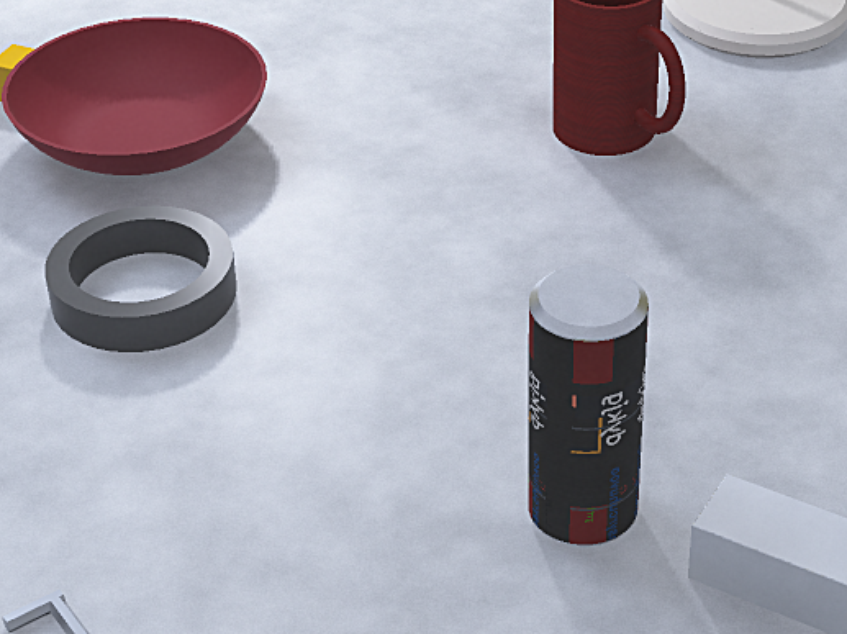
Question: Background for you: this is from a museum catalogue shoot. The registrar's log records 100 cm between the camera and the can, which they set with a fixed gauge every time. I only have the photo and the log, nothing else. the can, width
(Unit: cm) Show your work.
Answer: Depth = 100.0 cm (as stated)
Edge pixels: (530, 404), (643, 405)
Size in pixels = √((643 - 530)² + (405 - 404)²) = 113 px
Focal length ≈ 1890 px
Real size = depth · size in pixels / focal length = 100.0 · 113 / 1890 = 6.0 cm
